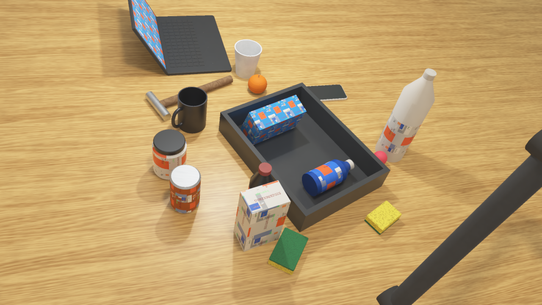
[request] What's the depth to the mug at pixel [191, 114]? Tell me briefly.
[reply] About 126.4 cm from the camera.
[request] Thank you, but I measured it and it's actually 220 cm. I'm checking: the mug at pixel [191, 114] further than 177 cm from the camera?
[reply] yes
